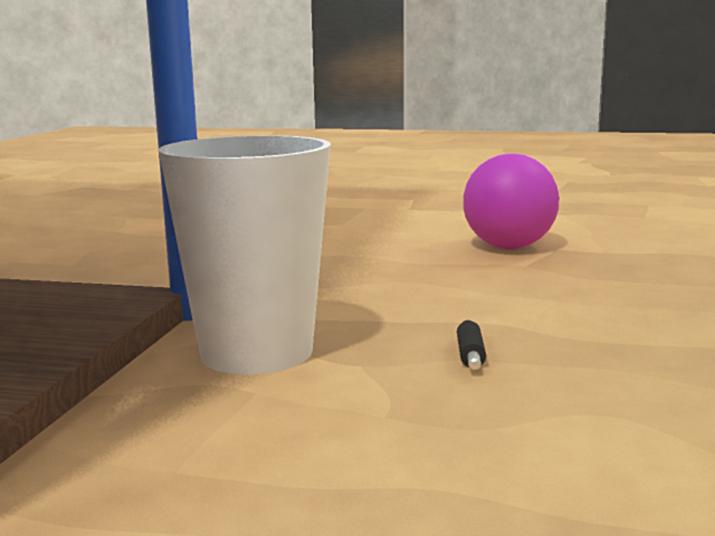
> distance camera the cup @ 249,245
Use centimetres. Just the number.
35.8
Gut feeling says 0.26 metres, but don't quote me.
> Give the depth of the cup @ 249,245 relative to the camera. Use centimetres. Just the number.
35.8
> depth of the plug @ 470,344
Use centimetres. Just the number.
38.1
